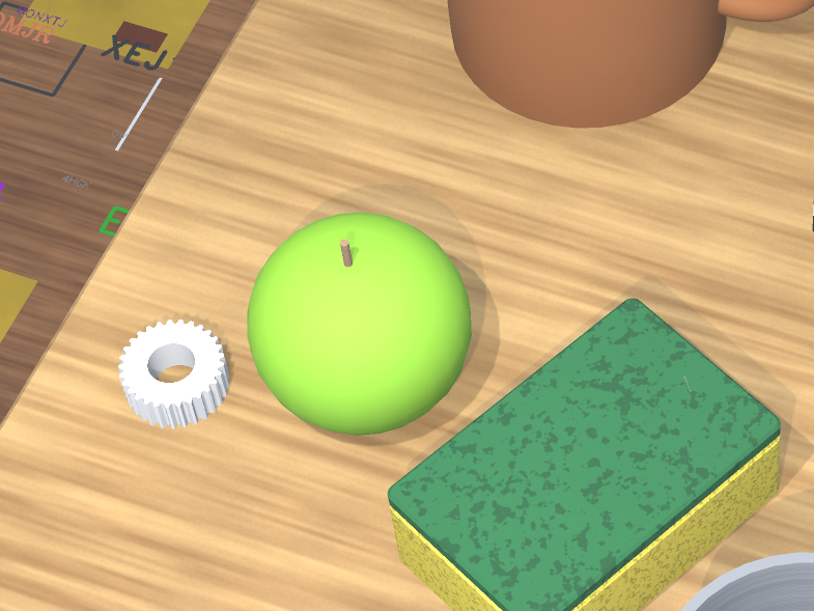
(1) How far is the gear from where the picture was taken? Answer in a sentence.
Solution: The camera is 33.7 inches from the gear.
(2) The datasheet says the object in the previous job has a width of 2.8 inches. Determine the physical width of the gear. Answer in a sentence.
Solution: It's about 1.2 inches across.
